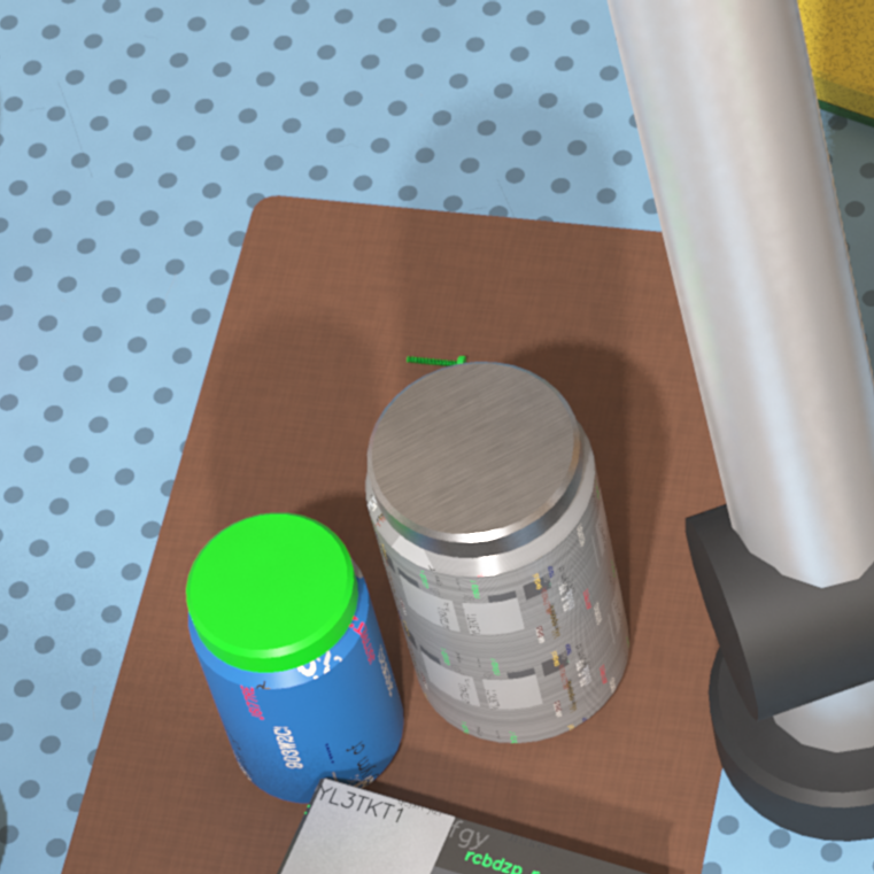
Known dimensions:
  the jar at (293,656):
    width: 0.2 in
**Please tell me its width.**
It looks closer to 0.2 ft, so I'd double-check that 0.2 in.

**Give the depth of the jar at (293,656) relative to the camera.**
approx. 4.9 ft

